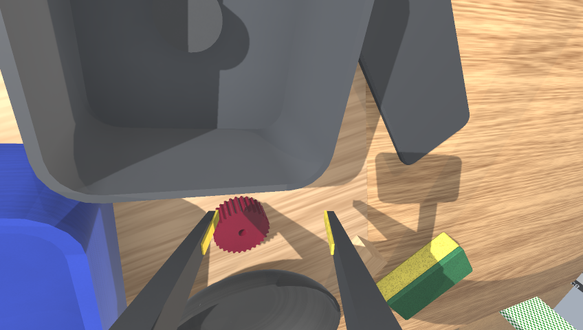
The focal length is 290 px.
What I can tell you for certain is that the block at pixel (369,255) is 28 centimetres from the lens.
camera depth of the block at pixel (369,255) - 28 centimetres
